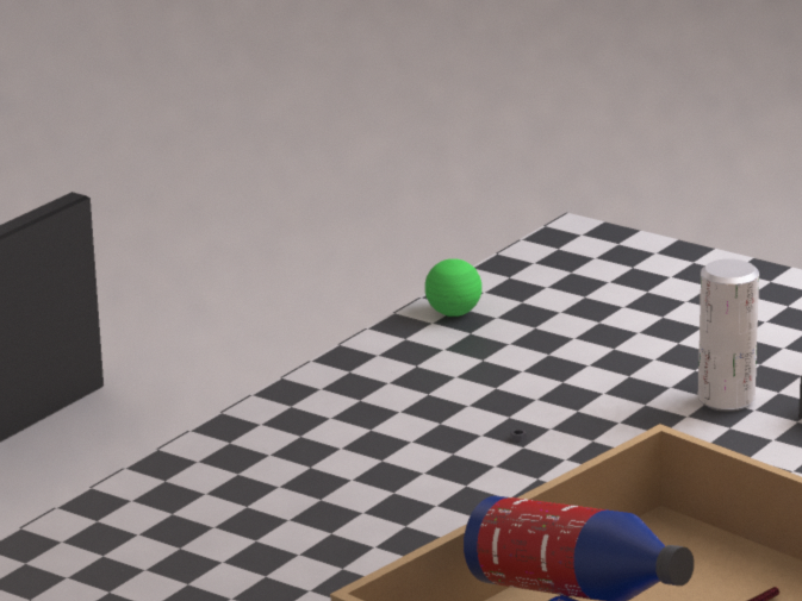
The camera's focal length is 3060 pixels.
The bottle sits 232 centimetres from the camera.
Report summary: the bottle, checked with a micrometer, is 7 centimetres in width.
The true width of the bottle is 7 centimetres.
